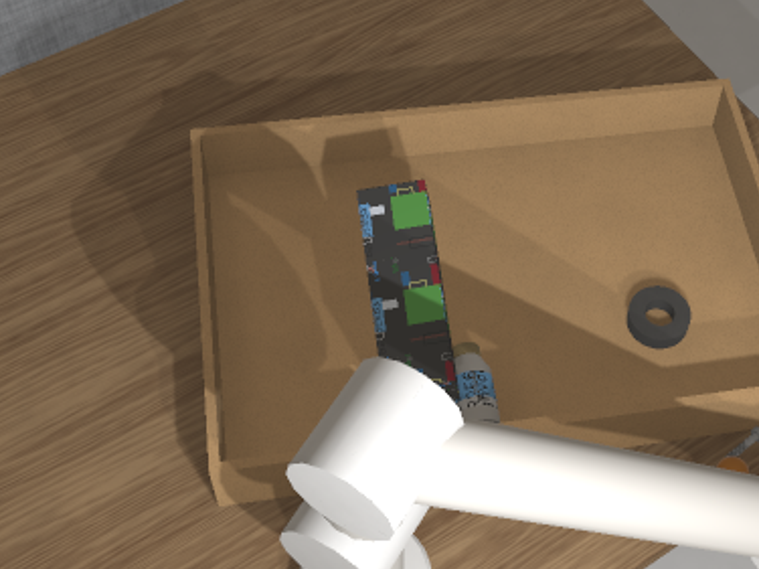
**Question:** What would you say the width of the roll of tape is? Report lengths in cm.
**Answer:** 6 centimetres

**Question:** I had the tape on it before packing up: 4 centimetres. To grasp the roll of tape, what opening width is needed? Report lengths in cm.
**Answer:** 4 centimetres

